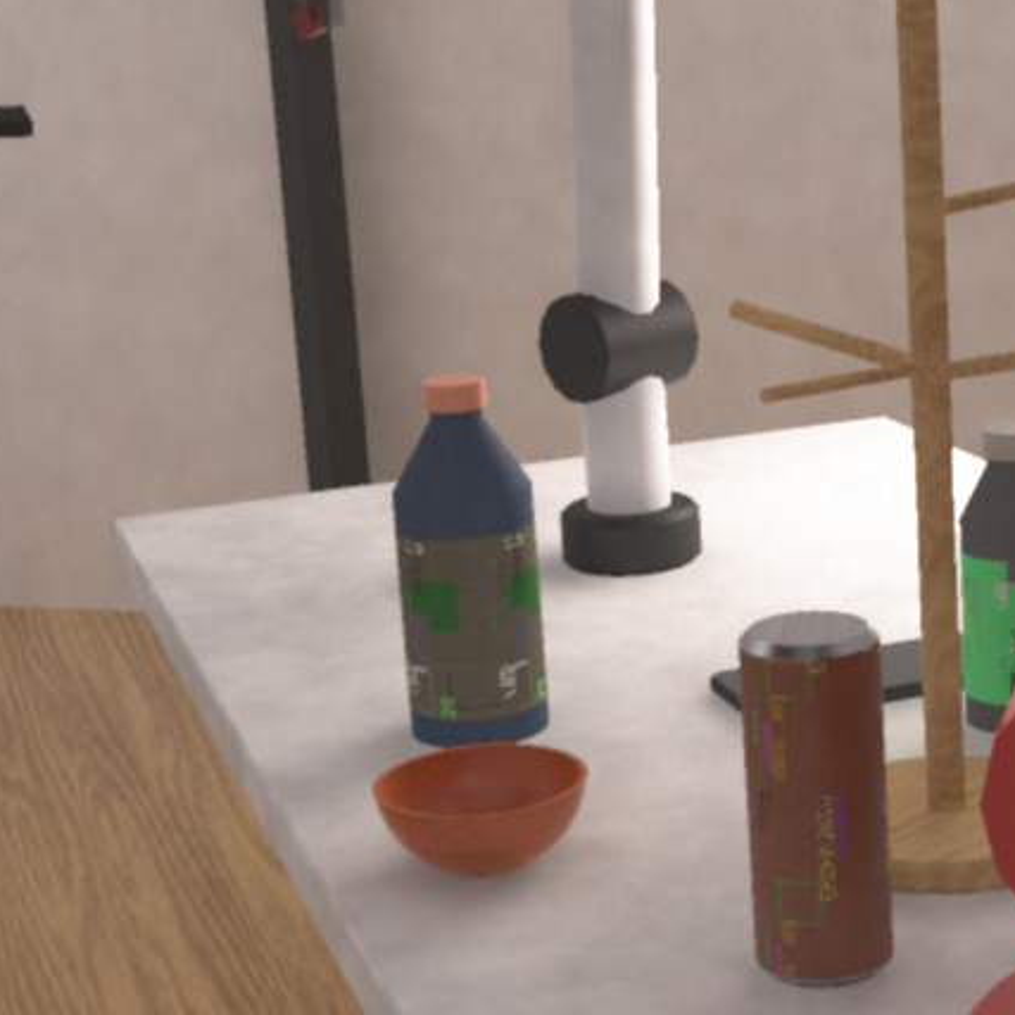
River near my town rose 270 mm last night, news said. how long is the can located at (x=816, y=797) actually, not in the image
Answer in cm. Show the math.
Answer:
Depth ≈ 96.0 cm
Edges: (807, 611), (824, 986)
Size in the image = √((824 − 807)² + (986 − 611)²) = 375 px
Focal length ≈ 2580 px
True size = depth × size in the image ÷ focal length = 96.0 × 375 ÷ 2580 = 14.0 cm
